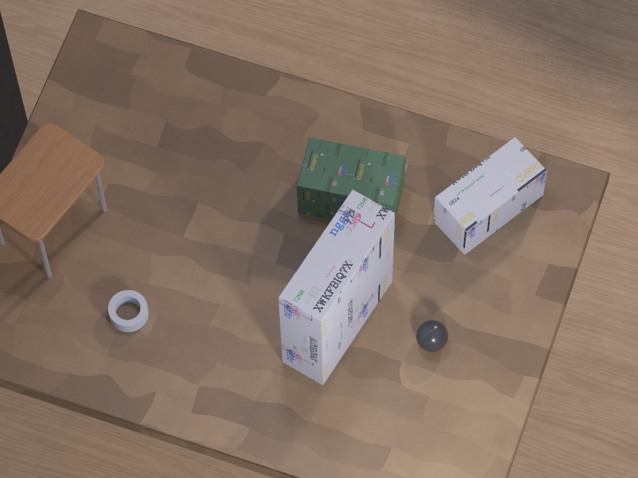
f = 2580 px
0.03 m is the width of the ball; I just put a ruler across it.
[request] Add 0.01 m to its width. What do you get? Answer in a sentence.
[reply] That comes to 0.04 m.
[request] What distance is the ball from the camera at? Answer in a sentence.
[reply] The ball sits 2.42 m from the camera.
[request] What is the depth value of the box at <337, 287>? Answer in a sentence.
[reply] The range from the camera to the box at <337, 287> is 2.3 m.
